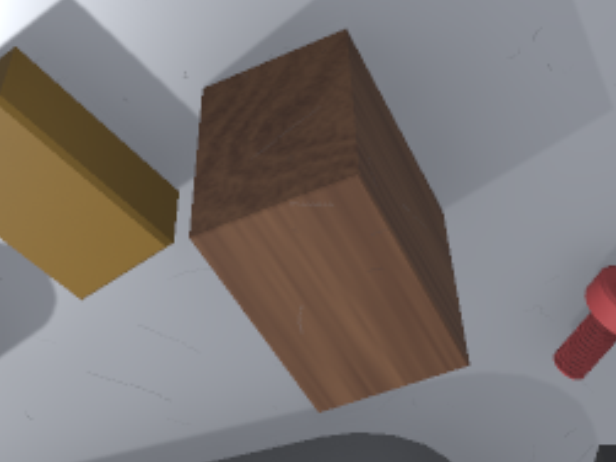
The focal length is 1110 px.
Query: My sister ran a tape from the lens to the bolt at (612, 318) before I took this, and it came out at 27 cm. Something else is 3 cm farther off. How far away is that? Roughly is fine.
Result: 30 cm
